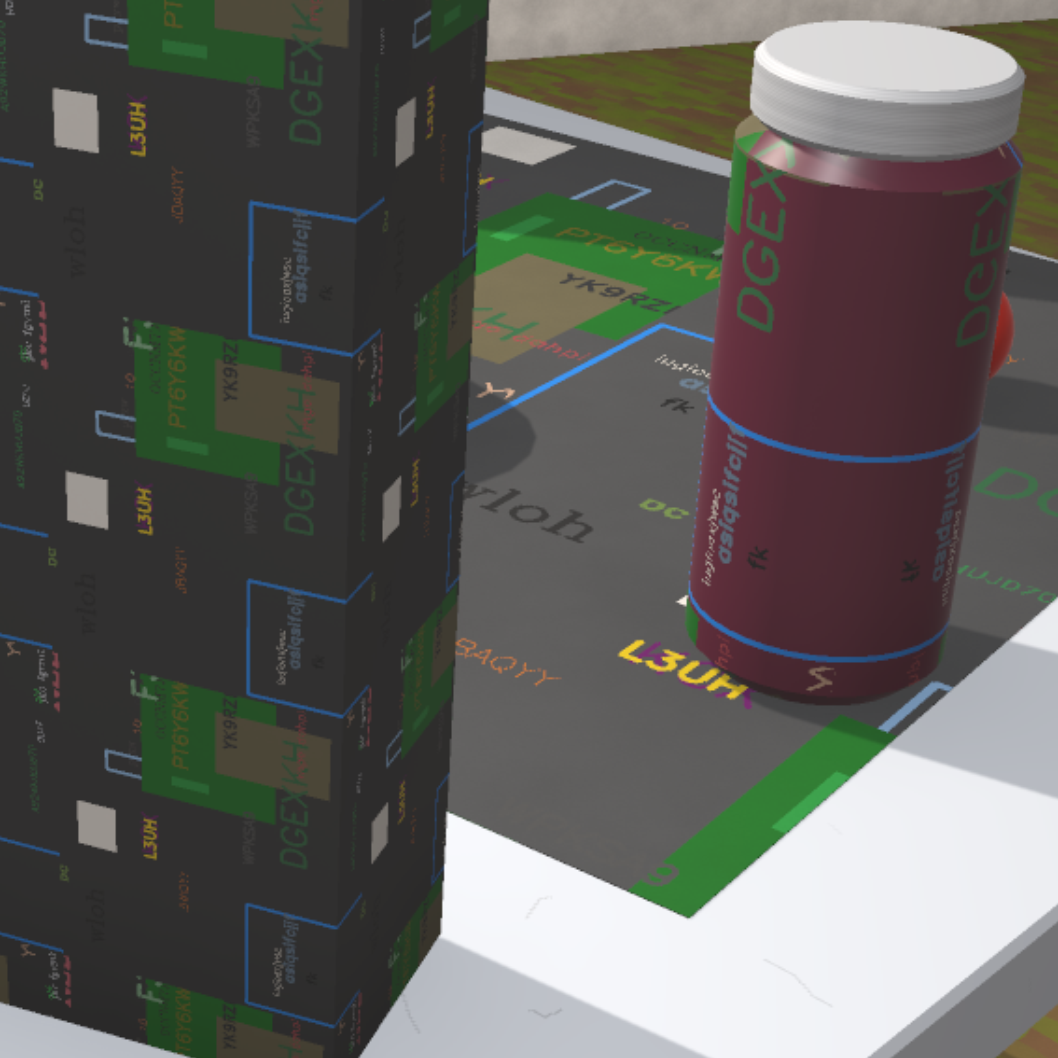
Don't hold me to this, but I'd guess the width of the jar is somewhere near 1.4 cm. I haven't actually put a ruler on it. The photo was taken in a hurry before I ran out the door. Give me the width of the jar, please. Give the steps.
Depth ≈ 53.8 cm
Edge pixels: (713, 341), (986, 384)
Size in the image = √((986 − 713)² + (384 − 341)²) = 276 px
Focal length ≈ 2440 px
Real size = depth × size in the image ÷ focal length = 53.8 × 276 ÷ 2440 = 6.1 cm
